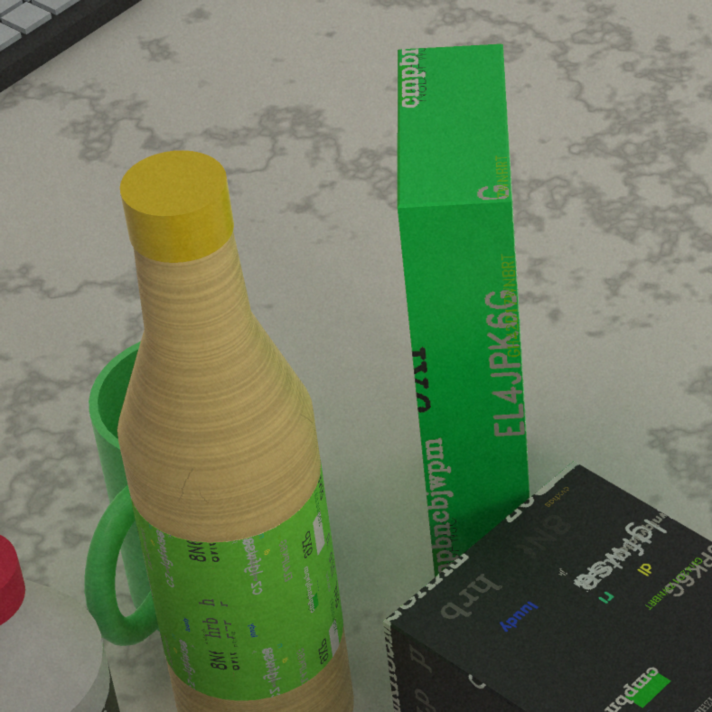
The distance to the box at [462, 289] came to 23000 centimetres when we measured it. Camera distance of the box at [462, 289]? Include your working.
23000 centimetres can't be right, so I'll go by the picture.
Real size ≈ 3.5 cm
Edges: (408, 313), (518, 307)
Apparent size = sqrt((518 - 408)^2 + (313 - 307)^2) = 110 px
Focal length ≈ 2440 px
Depth = focal length * real size / apparent size = 2440 * 3.5 / 110 = 77.6 cm
